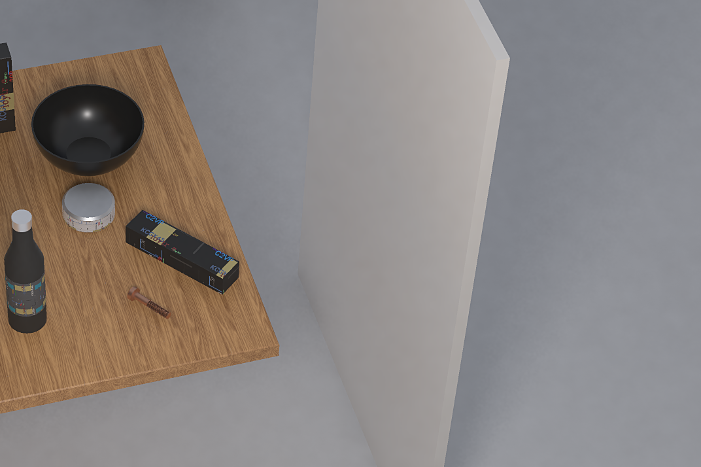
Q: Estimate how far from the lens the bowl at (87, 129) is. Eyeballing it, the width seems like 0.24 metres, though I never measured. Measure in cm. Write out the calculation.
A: Actual span ≈ 18.3 cm
Edge pixels: (32, 130), (143, 130)
Span in the image = 143 − 32 = 111 px
Focal length ≈ 2250 px
Distance from the camera = focal length × actual span / span in the image = 2250 × 18.3 / 111 = 370.9 cm
